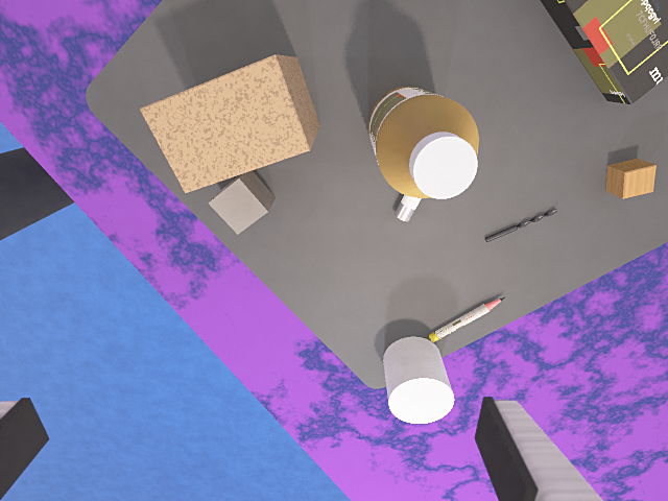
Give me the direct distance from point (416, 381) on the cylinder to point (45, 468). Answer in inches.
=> 104.6
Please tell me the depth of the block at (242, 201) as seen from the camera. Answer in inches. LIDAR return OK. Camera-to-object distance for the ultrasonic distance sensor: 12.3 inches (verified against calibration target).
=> 11.5
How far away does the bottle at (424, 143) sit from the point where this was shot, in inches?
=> 6.8
